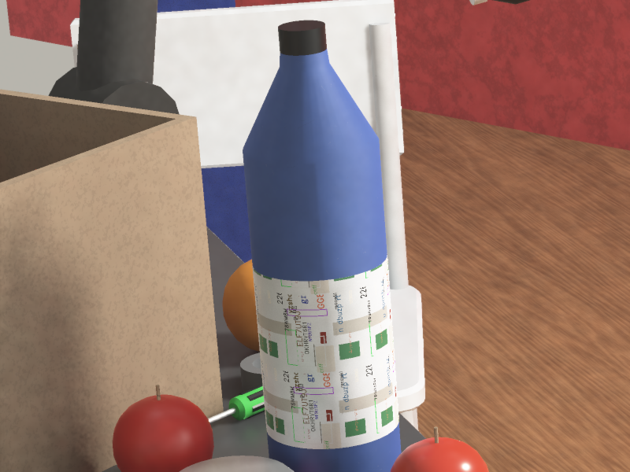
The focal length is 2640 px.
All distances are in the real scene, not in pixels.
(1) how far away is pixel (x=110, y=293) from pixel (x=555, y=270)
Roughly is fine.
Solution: About 11 ft apart.
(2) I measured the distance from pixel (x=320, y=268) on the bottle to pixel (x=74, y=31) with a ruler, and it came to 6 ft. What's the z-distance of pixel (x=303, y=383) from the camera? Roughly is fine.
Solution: Depth: 6 ft.
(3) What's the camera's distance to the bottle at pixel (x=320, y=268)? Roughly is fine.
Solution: 6 ft from the camera.
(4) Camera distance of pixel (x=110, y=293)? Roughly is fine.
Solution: 6 ft from the camera.
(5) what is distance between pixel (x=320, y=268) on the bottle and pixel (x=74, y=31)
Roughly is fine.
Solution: Based on your figure, 6 ft.
